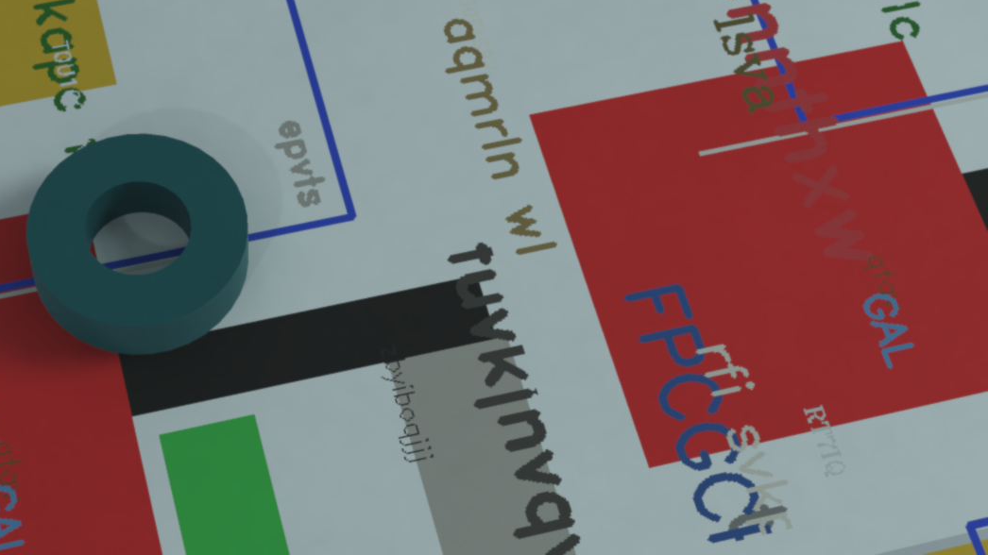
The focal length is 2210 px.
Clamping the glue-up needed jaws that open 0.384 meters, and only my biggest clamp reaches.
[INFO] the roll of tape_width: 0.065 meters
